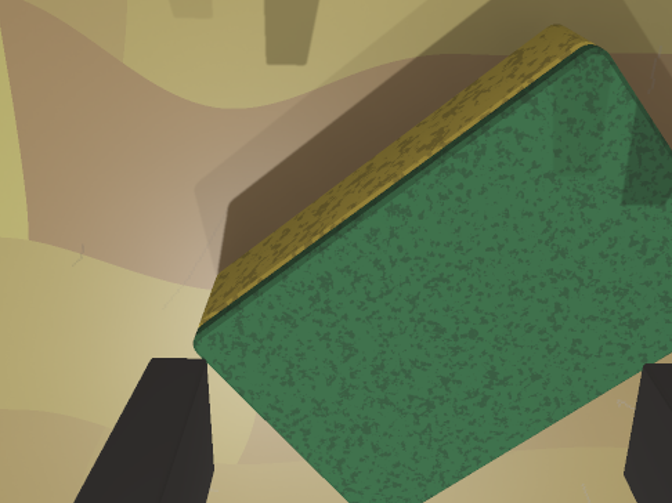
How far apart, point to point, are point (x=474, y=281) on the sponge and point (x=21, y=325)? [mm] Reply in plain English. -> As the crow flies, point (x=474, y=281) on the sponge to point (x=21, y=325) is 125 mm.
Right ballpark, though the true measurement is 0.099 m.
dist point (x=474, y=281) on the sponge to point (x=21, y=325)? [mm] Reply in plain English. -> The segment joining point (x=474, y=281) on the sponge and point (x=21, y=325) has a length of 99 mm.
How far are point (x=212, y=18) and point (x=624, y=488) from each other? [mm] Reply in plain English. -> The 3D distance between point (x=212, y=18) and point (x=624, y=488) comes to 142 mm.
